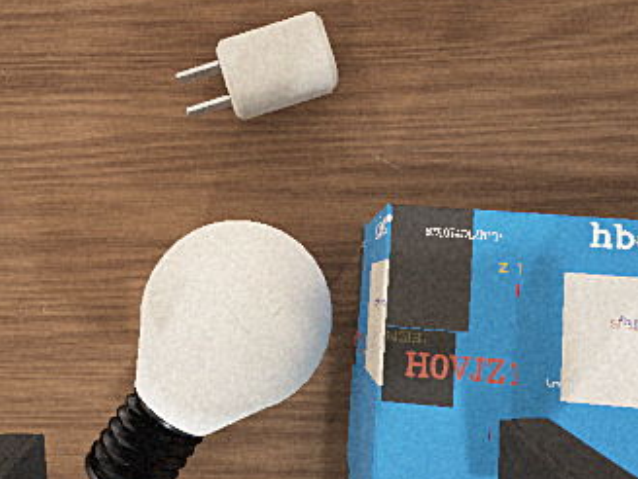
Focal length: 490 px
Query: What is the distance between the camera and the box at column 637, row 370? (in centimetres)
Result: about 11.6 centimeters
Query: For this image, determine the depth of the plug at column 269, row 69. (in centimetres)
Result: about 16 centimeters
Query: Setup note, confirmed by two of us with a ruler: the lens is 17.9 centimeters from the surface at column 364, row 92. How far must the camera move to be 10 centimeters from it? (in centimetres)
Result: 7.9 centimeters
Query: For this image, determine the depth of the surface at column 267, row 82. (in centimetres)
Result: about 16 centimeters
